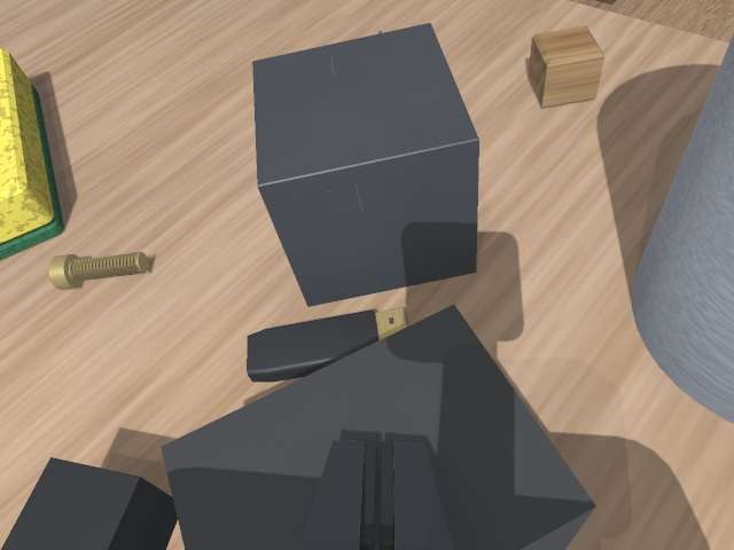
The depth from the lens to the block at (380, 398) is 12 cm.
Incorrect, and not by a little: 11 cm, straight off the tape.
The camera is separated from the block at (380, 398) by 11 cm.
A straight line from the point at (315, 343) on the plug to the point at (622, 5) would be 157 cm long.
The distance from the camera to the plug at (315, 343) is 16 cm.
